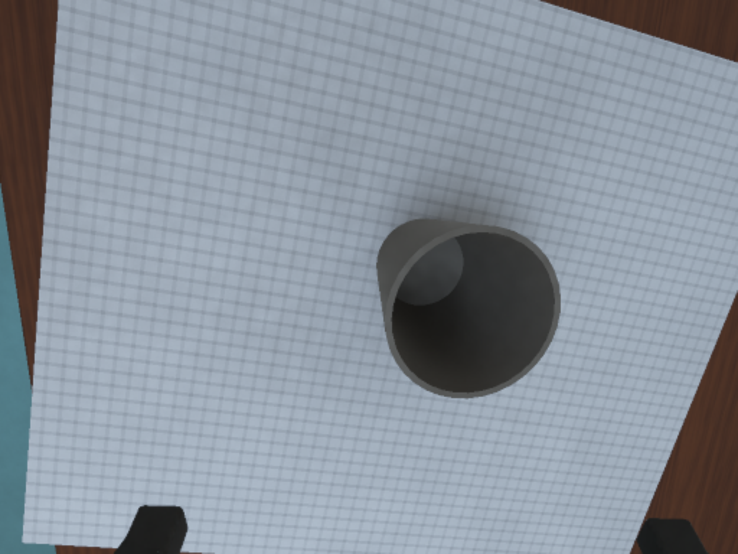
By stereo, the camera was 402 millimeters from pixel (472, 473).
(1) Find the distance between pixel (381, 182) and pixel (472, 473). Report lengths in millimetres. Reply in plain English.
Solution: The vector from pixel (381, 182) to pixel (472, 473) has a length of 242 mm.
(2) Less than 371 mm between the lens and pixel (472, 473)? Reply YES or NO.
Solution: NO
